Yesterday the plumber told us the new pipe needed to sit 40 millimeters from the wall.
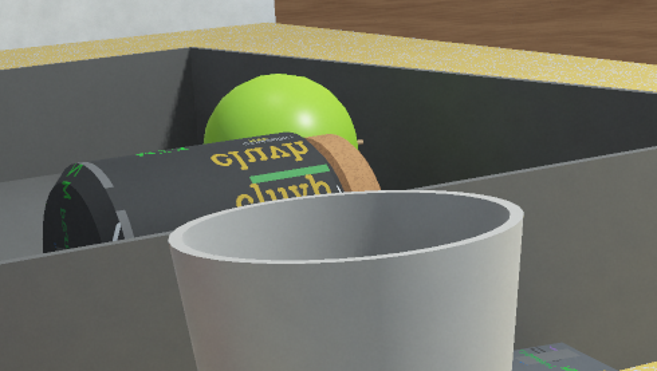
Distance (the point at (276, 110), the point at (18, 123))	329 millimeters
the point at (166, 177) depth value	581 millimeters
